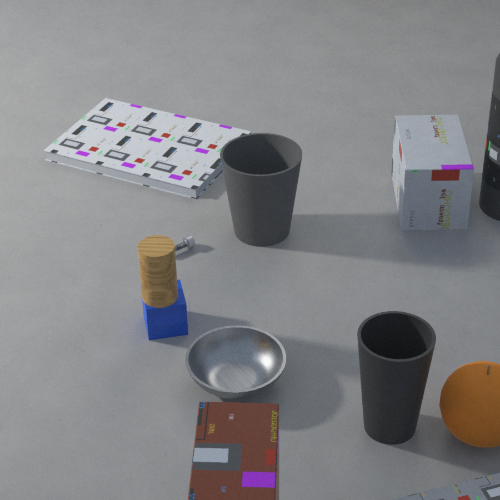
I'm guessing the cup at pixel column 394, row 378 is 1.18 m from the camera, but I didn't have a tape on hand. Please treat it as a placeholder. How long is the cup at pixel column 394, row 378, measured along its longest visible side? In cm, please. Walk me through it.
Distance from the camera: about 106.2 cm
Edge pixels: (394, 311), (404, 442)
Size in the image = sqrt((404 - 394)^2 + (442 - 311)^2) = 131 px
Focal length: about 1170 px
Physical size = distance from the camera * size in the image / focal length = 106.2 * 131 / 1170 = 11.9 cm
